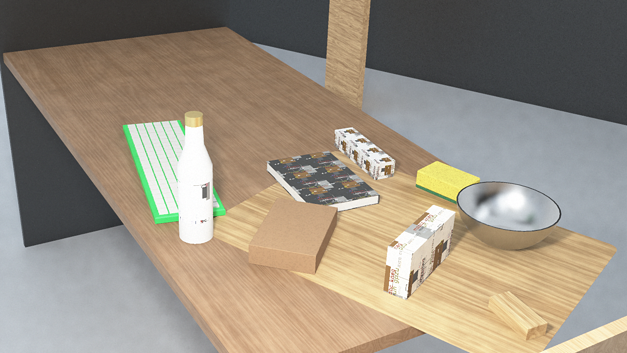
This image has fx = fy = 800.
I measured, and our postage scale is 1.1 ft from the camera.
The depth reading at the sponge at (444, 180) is 5.2 ft.
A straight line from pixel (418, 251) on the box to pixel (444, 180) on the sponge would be 1.1 ft long.
